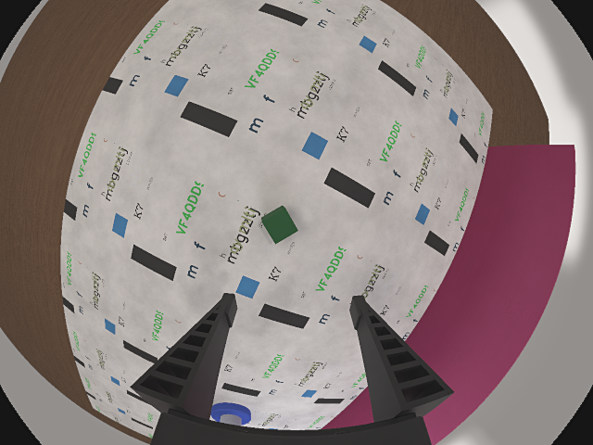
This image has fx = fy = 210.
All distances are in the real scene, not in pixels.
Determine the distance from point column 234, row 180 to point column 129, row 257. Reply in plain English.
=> About 19.5 cm.
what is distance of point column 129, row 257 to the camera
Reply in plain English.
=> Somewhere near 23.3 cm.
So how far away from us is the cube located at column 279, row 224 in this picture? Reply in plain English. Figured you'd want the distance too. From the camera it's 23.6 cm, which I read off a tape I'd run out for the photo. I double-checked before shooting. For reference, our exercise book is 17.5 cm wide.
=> I'll go with the given 23.6 cm.
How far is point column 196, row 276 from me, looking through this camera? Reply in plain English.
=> 26 cm.
